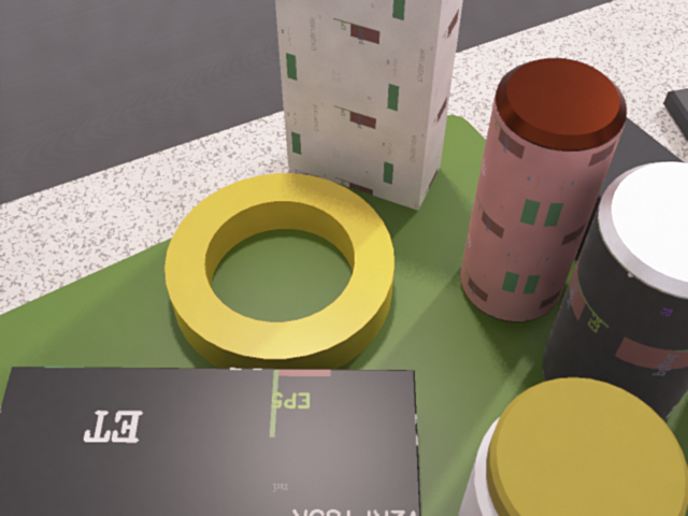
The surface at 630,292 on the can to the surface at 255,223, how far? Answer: Around 21.5 cm
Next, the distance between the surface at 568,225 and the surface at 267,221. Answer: Around 16.9 cm
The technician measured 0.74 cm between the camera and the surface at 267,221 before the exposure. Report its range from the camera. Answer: That 0.74 cm doesn't fit this picture. I'd estimate 46.4 cm.
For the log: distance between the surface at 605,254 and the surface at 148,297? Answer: Around 23.7 cm
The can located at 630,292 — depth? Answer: Around 31.6 cm
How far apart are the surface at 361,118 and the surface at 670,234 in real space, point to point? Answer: Around 18 cm
